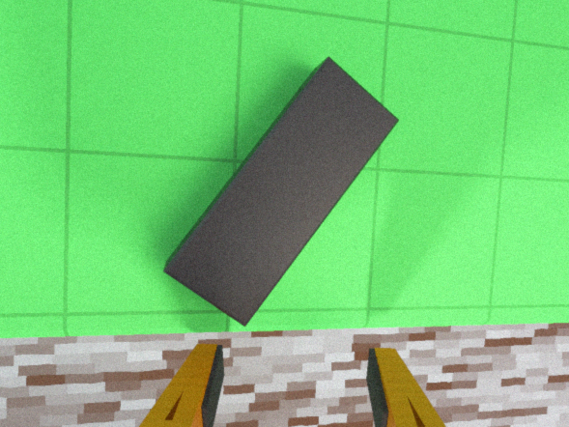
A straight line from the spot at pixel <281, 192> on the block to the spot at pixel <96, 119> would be 0.04 meters long.
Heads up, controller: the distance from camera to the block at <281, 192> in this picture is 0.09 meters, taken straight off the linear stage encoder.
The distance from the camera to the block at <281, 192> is 0.09 meters.
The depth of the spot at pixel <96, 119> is 0.09 meters.
